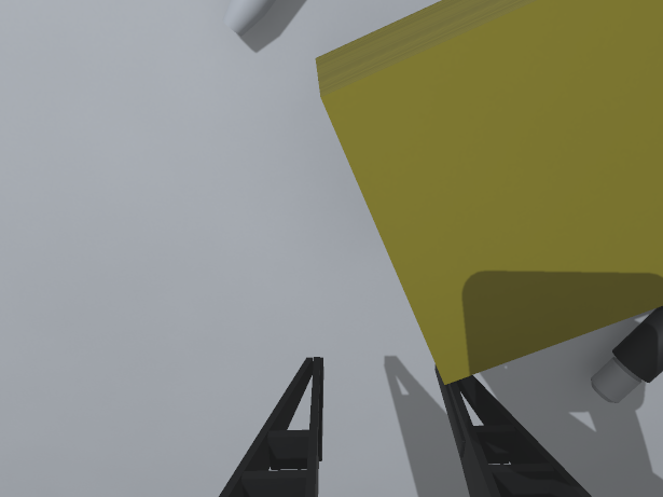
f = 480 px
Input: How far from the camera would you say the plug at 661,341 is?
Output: Looks like 15.1 cm.
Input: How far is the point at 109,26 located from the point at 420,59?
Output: My estimate is 8.6 cm.
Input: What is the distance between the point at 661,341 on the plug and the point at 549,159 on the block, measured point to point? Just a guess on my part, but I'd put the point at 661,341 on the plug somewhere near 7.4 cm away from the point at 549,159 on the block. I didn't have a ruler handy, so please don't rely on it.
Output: That's roughly 11.4 cm.
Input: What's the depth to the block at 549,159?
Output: Around 7.4 cm.
